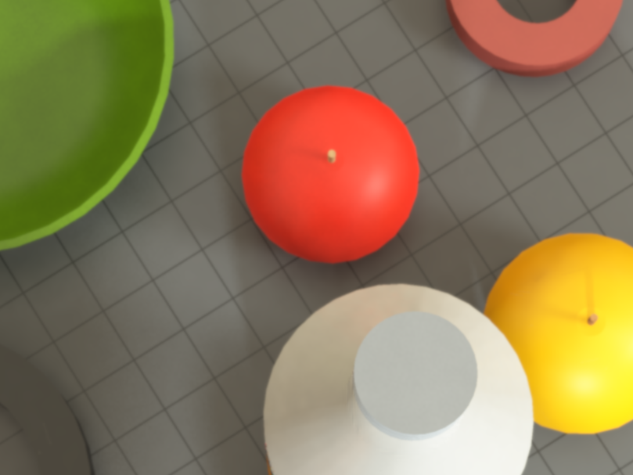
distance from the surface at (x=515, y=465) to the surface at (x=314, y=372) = 65 millimeters
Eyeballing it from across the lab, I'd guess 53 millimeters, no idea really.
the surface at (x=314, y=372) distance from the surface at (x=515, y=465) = 65 millimeters
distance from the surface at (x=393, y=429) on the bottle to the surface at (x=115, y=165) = 309 millimeters
